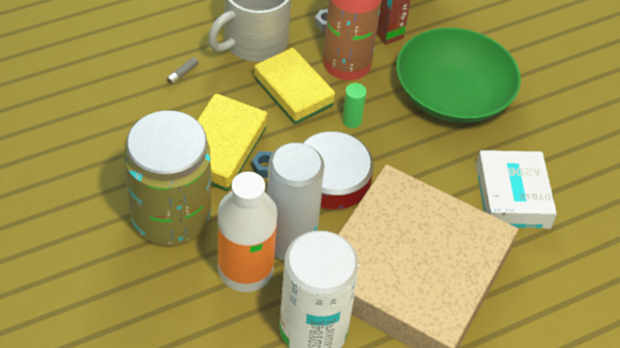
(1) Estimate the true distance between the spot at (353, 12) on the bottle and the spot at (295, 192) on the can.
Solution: 264 mm
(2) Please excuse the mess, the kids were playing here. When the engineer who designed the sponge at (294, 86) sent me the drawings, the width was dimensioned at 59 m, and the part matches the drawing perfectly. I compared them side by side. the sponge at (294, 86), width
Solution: About 59 mm, going by the photo. Is 59 m a typo?
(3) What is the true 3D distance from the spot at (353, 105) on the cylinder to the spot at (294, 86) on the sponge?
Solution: 77 mm
